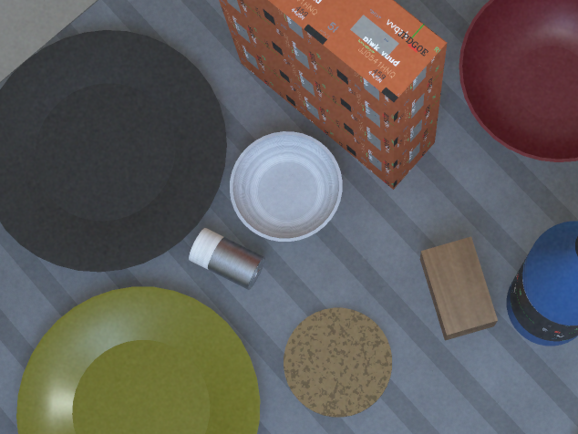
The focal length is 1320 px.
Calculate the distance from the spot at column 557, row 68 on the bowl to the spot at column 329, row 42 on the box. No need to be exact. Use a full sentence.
From the spot at column 557, row 68 on the bowl to the spot at column 329, row 42 on the box it is 0.35 meters.
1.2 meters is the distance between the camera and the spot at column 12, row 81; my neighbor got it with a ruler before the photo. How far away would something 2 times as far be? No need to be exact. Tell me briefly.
It works out to 2.4 meters.
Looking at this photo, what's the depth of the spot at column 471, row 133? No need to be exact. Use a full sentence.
The z-distance from the camera to the spot at column 471, row 133 is 1.17 meters.
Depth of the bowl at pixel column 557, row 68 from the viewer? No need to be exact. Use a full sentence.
Measured from the camera, the bowl at pixel column 557, row 68 is 1.17 meters away.
